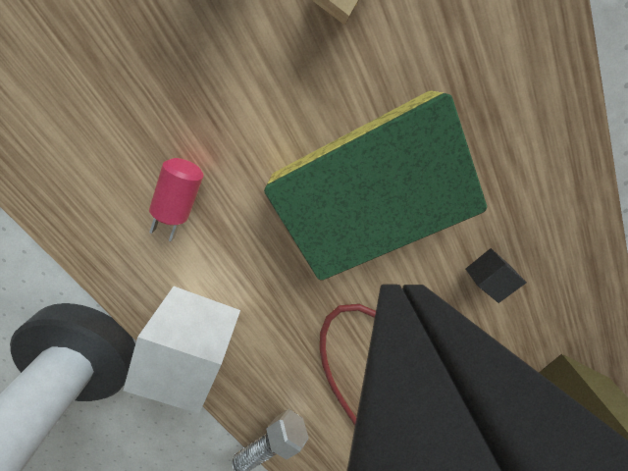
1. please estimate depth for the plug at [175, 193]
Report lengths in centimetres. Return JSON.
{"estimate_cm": 18.9}
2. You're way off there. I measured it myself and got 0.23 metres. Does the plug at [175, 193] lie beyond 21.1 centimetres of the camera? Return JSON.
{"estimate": true}
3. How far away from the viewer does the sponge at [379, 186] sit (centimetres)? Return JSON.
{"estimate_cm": 21.7}
